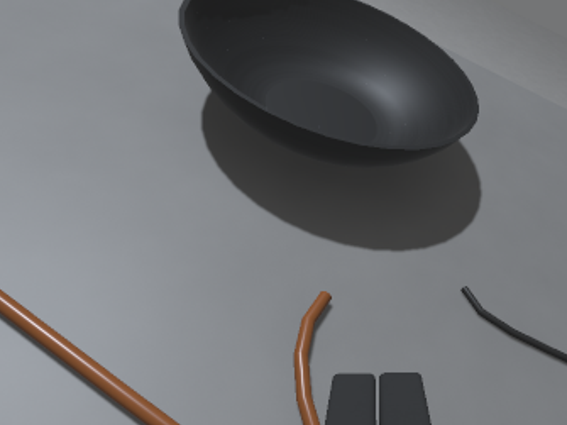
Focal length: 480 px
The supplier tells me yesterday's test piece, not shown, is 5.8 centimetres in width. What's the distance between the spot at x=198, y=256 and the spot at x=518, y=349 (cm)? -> 16.3 centimetres
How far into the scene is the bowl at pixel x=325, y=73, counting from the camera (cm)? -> 36.3 centimetres
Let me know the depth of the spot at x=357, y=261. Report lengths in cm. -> 24.3 centimetres
